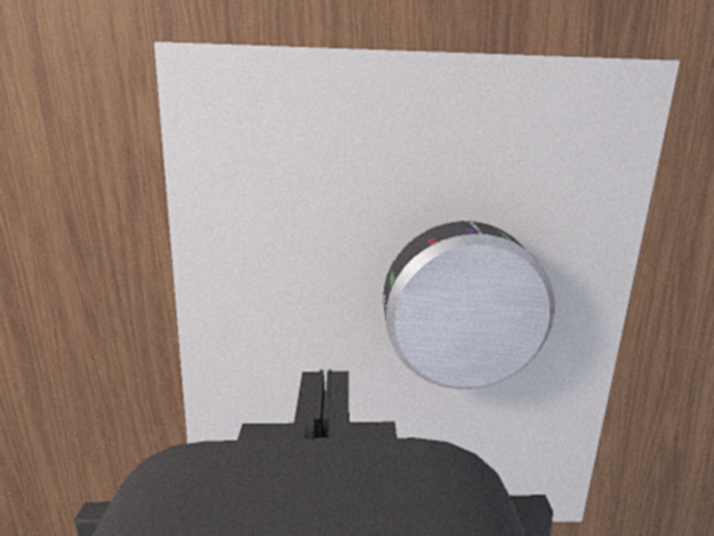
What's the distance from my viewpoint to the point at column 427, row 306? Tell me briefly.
The point at column 427, row 306 sits about 10.6 inches away.
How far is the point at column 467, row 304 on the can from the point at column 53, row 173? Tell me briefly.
It's about 8.6 inches.
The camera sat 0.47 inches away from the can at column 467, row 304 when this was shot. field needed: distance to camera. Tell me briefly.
0.47 inches can't be right. It looks like about 10.6 inches.
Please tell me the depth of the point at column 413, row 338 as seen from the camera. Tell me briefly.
That's 10.8 inches.
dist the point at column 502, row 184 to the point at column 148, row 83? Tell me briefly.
Straight line: 7.2 inches.
